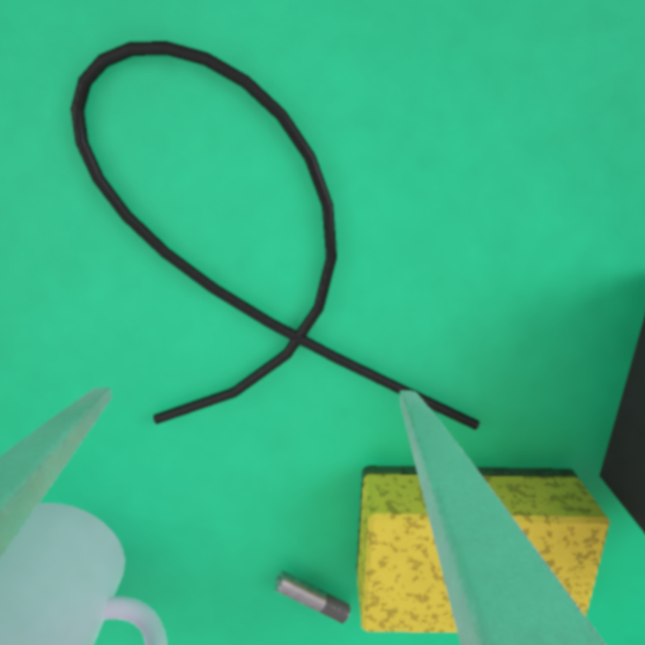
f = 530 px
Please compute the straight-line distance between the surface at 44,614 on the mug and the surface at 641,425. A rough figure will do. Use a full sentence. A straight line from the surface at 44,614 on the mug to the surface at 641,425 would be 28 centimetres long.
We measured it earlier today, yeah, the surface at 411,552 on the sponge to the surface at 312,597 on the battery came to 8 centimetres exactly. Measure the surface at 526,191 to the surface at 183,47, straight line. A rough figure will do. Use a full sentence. The distance from the surface at 526,191 to the surface at 183,47 is 15 centimetres.
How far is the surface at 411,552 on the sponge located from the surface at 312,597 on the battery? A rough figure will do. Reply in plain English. Straight-line distance, the surface at 411,552 on the sponge to the surface at 312,597 on the battery: 8 centimetres.
